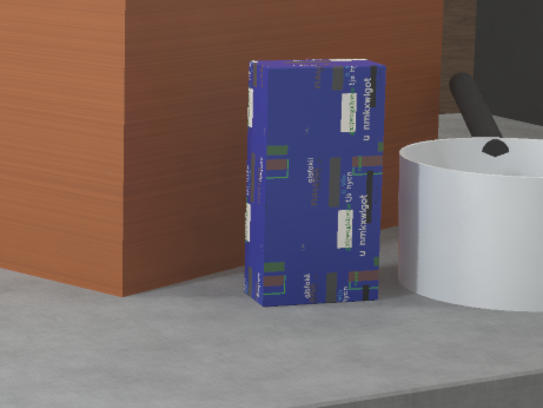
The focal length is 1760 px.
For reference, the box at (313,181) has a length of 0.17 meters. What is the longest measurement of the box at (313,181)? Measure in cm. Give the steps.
Real size = 17.0 cm, as given
There's nothing to calculate: the length is 17.0 cm.
